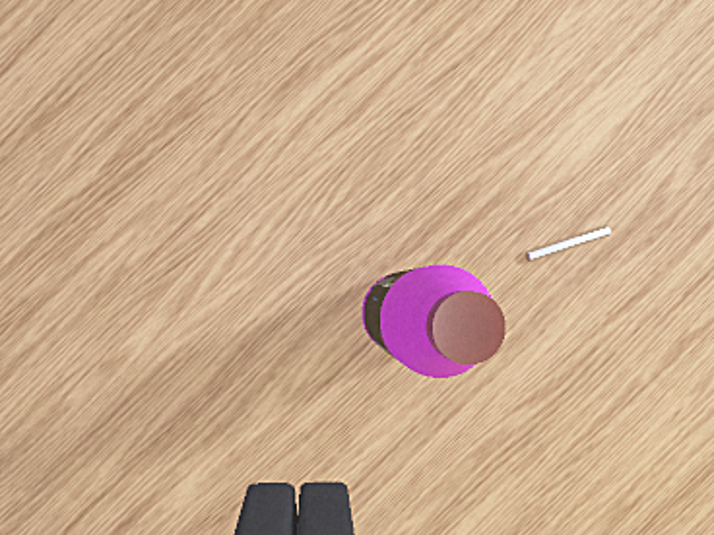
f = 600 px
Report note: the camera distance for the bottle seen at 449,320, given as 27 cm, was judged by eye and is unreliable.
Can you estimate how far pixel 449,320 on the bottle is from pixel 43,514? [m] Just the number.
0.317
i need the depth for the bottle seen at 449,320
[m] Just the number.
0.241
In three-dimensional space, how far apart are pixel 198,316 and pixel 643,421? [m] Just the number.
0.318
